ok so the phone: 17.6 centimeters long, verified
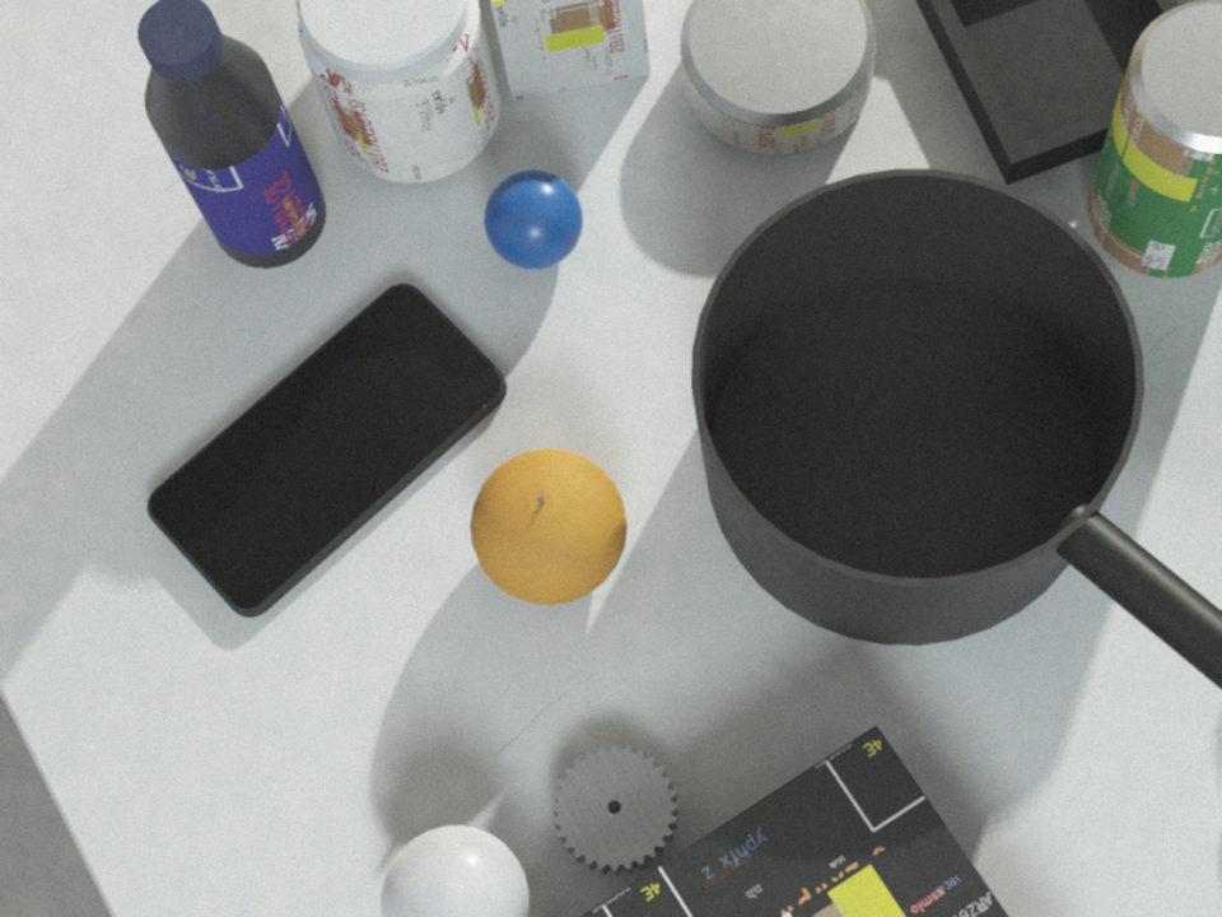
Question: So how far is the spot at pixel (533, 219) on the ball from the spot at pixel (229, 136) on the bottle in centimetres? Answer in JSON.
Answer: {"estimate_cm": 15.7}

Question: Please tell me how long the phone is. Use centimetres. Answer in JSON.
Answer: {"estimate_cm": 17.6}

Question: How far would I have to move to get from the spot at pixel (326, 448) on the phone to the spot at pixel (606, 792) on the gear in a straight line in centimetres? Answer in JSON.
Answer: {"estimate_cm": 22.4}

